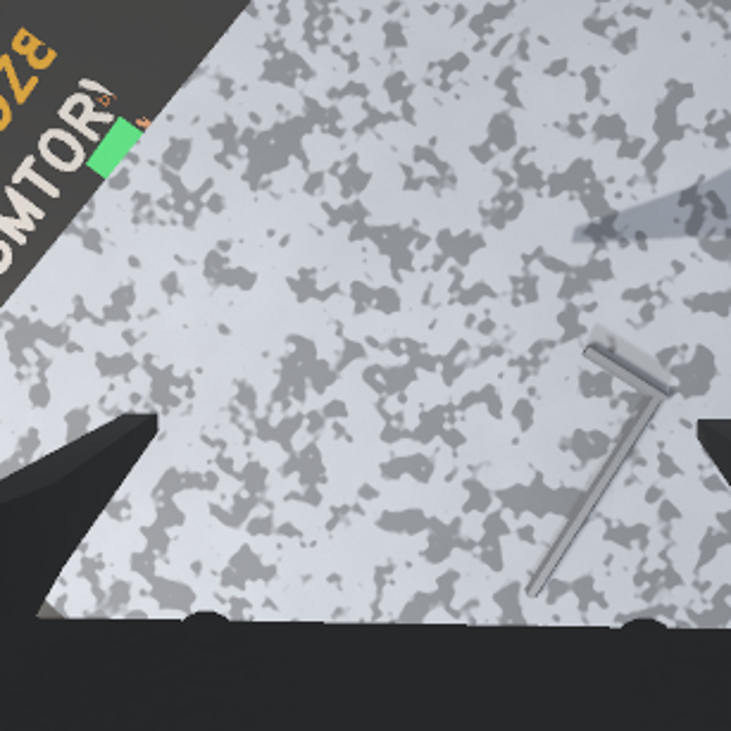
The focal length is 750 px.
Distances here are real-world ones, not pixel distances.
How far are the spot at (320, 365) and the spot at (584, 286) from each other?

3.6 inches.

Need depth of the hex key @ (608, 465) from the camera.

9.3 inches.

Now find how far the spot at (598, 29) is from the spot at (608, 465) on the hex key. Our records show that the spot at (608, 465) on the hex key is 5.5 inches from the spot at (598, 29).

5.5 inches.

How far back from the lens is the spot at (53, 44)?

9.9 inches.

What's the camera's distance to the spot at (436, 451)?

9.7 inches.

